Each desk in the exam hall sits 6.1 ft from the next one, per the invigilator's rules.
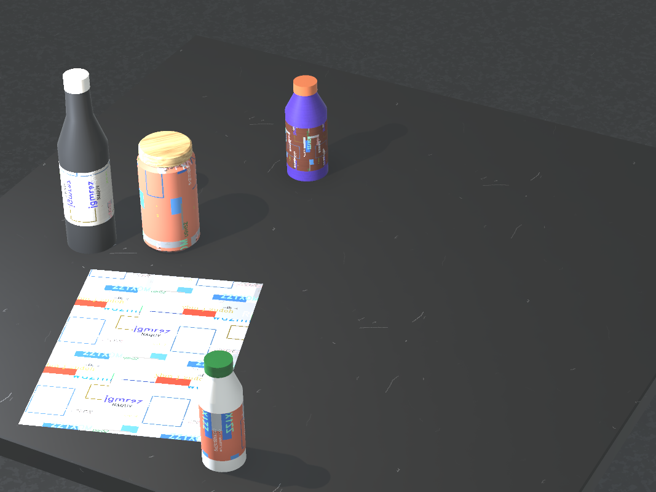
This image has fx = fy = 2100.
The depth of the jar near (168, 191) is 8.2 ft.
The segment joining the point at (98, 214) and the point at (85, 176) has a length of 0.2 ft.
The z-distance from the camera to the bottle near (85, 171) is 8.1 ft.
